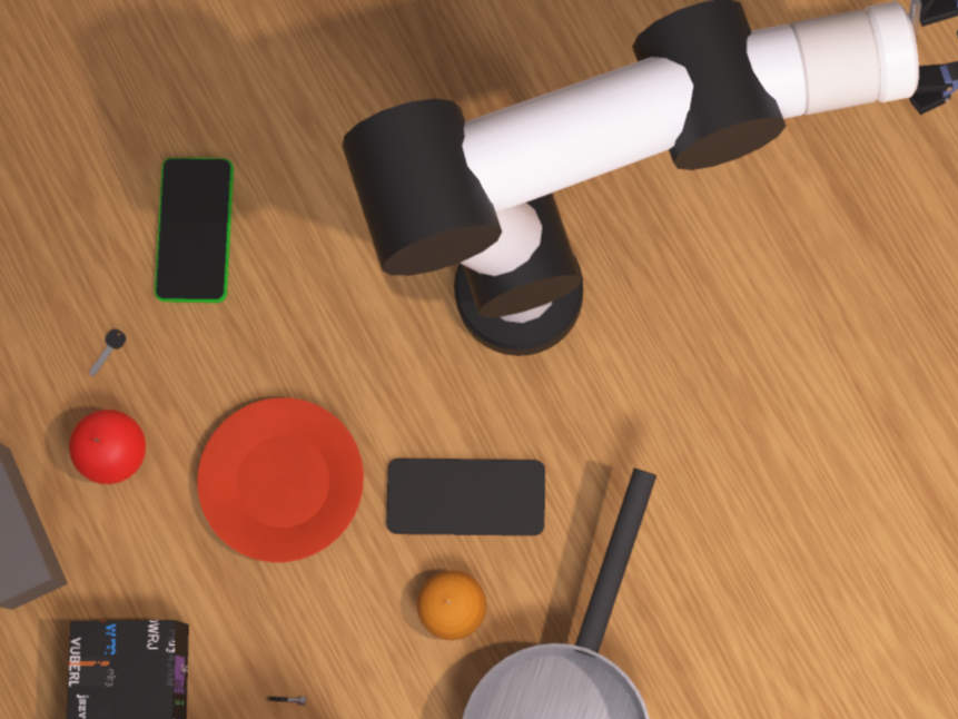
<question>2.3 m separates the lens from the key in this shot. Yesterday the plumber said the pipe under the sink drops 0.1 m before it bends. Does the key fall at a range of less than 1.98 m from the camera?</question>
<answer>Nope.</answer>
